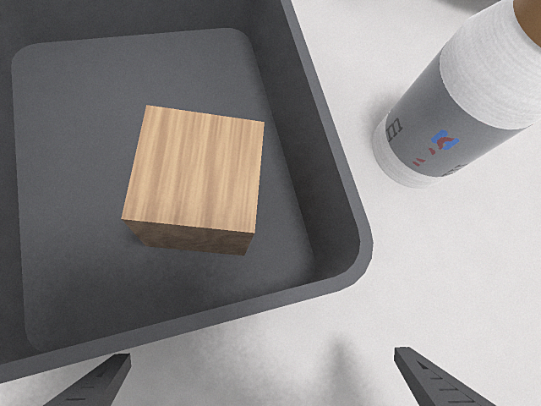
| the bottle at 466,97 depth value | 0.11 m |
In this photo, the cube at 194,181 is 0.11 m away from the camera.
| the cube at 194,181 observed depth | 0.11 m |
